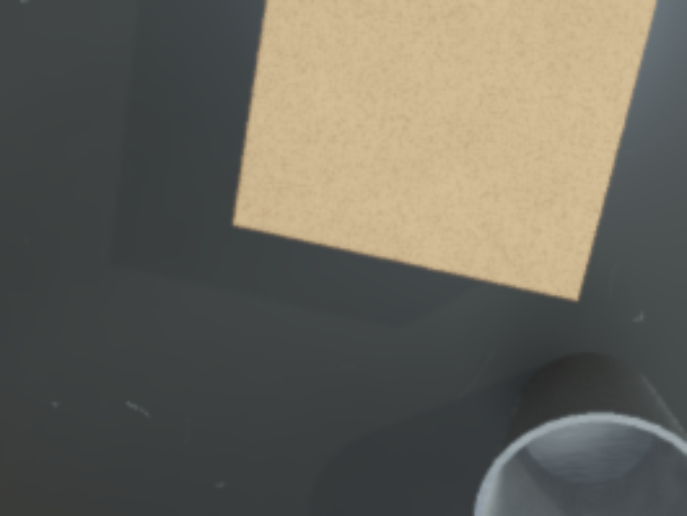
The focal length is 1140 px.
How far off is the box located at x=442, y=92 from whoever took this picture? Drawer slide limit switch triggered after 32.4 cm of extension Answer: 37.6 cm
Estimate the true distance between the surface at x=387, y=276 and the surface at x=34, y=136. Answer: 16.2 cm
